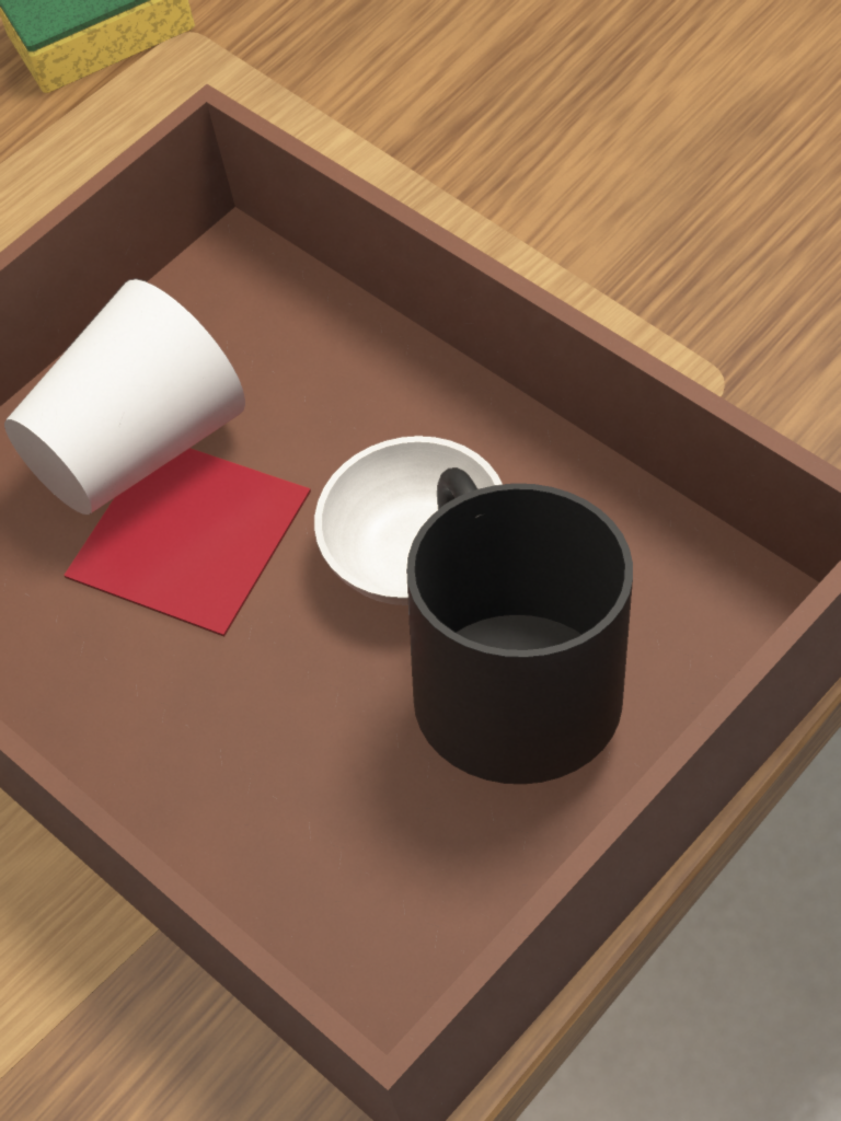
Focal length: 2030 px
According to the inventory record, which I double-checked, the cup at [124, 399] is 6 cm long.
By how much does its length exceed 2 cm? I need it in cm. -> 4 cm.
